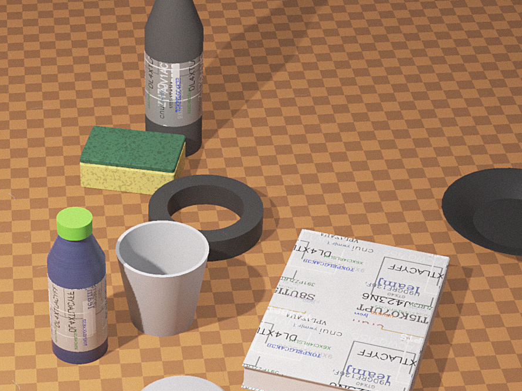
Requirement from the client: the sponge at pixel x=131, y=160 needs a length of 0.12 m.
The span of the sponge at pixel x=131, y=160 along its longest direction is 0.11 m.
